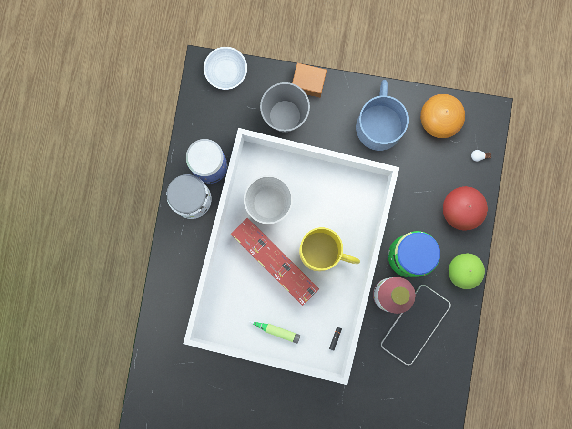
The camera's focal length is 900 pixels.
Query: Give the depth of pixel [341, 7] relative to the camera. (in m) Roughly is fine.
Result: Approx. 2.5 meters.
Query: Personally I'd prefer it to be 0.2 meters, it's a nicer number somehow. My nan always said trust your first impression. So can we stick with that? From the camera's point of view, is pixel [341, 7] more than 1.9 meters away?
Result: Yep.
